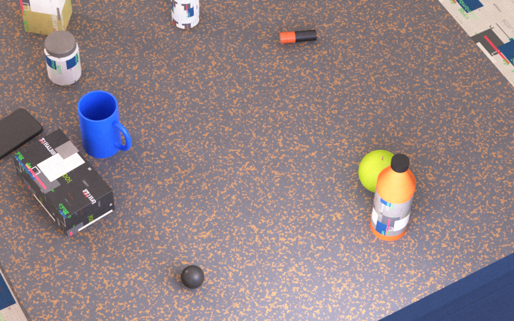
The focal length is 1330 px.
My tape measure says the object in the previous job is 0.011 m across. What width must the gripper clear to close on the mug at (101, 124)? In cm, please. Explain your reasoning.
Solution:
Distance ≈ 233.3 cm
Endpoints: (80, 131), (119, 117)
Apparent span = √((119 - 80)² + (131 - 117)²) = 41 px
Physical span = distance × apparent span / focal length = 233.3 × 41 / 1330 = 7.2 cm
